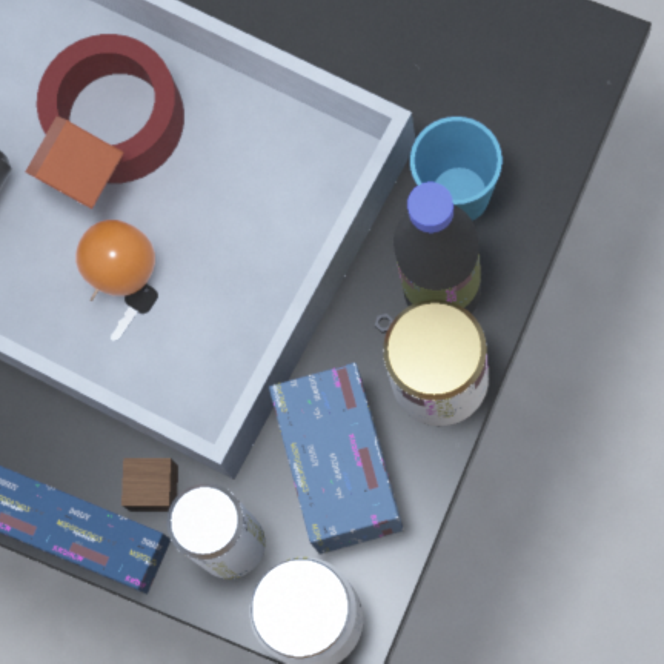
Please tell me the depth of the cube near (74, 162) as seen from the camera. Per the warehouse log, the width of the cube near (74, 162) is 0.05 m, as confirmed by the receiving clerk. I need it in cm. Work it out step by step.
True size = 5.0 cm (from the question)
Opposite edges: (42, 144), (106, 180)
Size in the image = sqrt((106 - 42)^2 + (180 - 144)^2) = 73 px
Focal length: about 2000 px
Depth = focal length * true size / size in the image = 2000 * 5.0 / 73 = 137.0 cm
